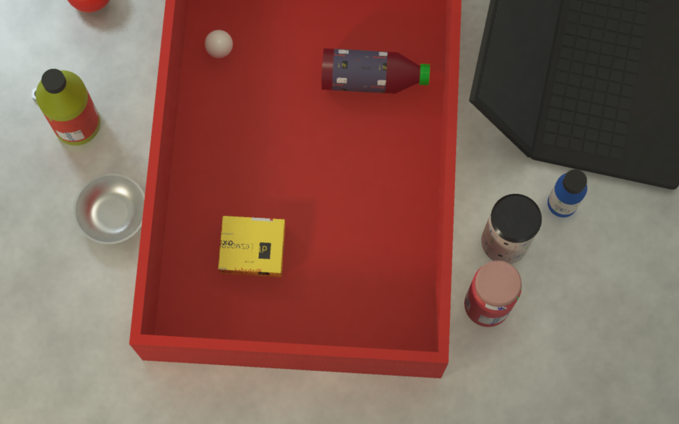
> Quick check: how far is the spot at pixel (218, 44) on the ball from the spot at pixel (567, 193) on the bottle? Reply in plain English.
My estimate is 0.53 metres.
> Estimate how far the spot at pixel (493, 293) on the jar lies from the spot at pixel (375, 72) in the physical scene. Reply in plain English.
It comes to 0.37 metres.
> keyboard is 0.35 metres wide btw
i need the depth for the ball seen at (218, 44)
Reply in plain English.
Around 1.84 metres.
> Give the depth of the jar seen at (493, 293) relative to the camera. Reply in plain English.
Depth: 1.65 metres.
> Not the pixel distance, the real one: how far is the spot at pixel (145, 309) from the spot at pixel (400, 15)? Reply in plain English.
approx 0.57 metres
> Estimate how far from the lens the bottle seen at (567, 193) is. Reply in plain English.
The camera is 1.74 metres from the bottle seen at (567, 193).
